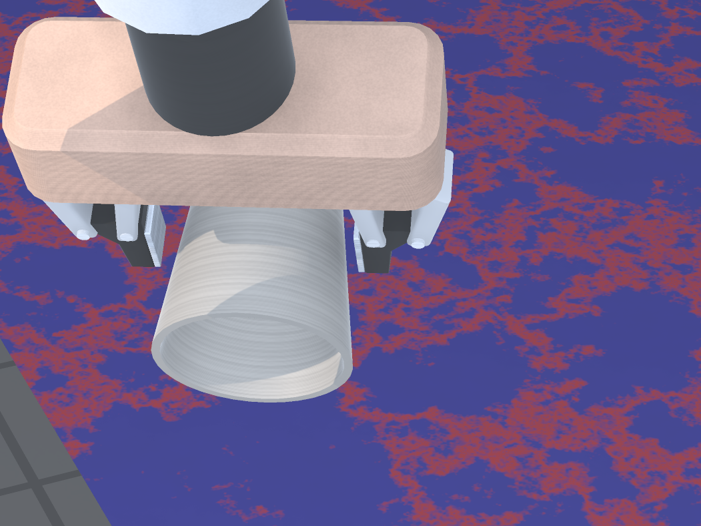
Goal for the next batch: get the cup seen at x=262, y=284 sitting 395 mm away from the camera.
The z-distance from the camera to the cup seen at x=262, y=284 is 705 mm.
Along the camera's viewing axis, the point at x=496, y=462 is 2567 mm out.
